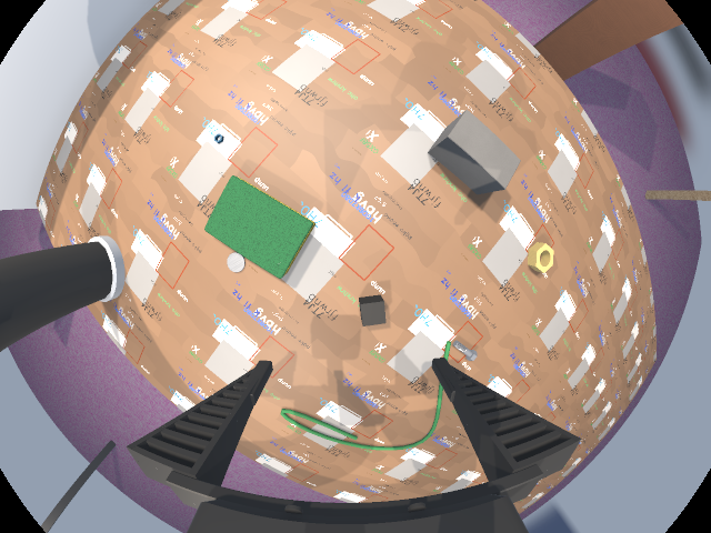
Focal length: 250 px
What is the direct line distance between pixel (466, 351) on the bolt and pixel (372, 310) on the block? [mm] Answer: 131
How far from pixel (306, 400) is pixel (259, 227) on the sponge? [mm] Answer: 210
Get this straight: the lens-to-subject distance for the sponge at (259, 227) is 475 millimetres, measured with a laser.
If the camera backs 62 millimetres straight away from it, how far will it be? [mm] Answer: 537
